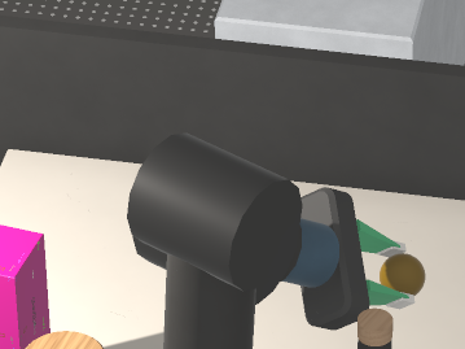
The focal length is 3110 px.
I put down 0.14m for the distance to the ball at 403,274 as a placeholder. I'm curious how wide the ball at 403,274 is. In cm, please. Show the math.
Distance from the camera ≈ 286.6 cm
Edge pixels: (380, 267), (424, 278)
Size in pixels = √((424 - 380)² + (278 - 267)²) = 45 px
True size = distance from the camera × size in pixels / focal length = 286.6 × 45 / 3110 = 4.1 cm
